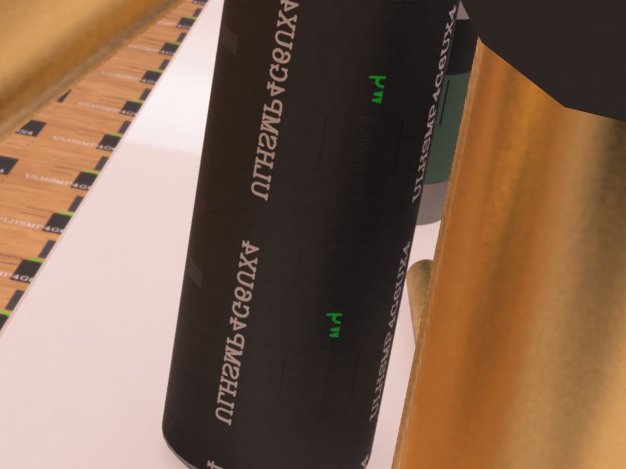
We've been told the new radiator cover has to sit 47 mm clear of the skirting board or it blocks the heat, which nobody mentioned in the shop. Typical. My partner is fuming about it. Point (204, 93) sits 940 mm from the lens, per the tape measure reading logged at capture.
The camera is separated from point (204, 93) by 940 mm.
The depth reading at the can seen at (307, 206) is 558 mm.
